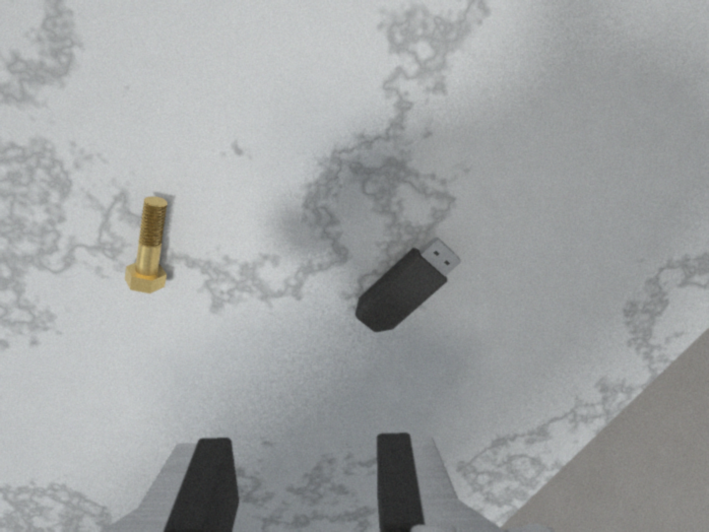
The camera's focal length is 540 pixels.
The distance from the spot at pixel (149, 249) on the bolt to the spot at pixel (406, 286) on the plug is 0.095 metres.
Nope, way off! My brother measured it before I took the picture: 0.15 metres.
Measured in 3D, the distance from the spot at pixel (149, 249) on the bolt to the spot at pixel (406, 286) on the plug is 0.15 metres.
